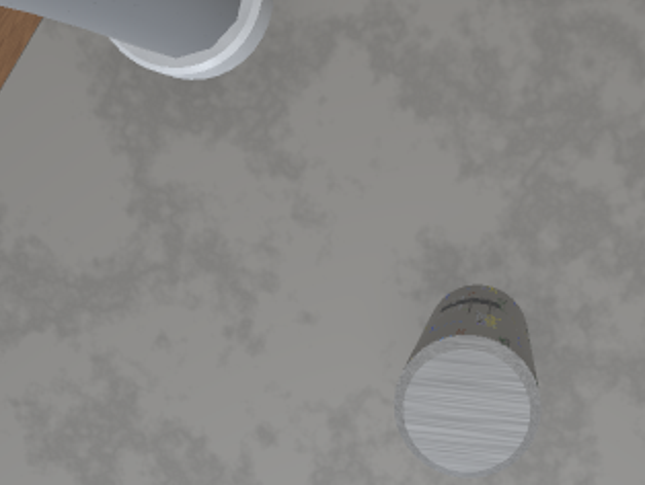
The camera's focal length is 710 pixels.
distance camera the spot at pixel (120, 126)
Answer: Approximately 41.1 cm.
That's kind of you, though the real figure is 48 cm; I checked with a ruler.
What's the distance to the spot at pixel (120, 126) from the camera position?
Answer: 48 cm.
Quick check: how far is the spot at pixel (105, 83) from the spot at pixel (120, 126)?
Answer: Approximately 2.8 cm.
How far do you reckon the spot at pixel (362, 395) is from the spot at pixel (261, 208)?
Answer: Approximately 13.6 cm.
